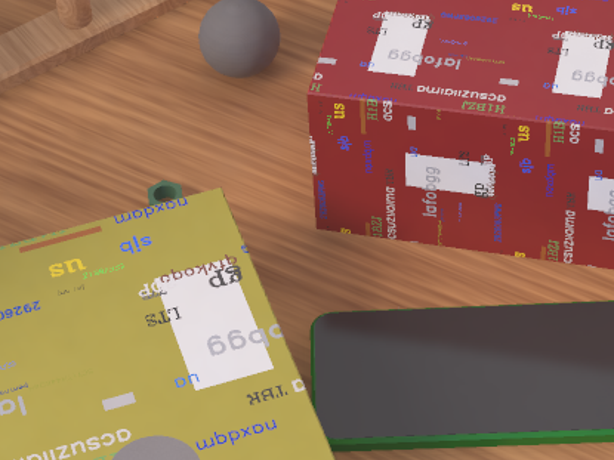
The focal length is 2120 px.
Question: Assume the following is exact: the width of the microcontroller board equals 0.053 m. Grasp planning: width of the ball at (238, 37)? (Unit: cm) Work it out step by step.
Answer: Distance from the camera: about 103.8 cm
Edges: (203, 19), (275, 55)
Size in the image = sqrt((275 - 203)^2 + (55 - 19)^2) = 80 px
True size = distance from the camera * size in the image / focal length = 103.8 * 80 / 2120 = 3.9 cm
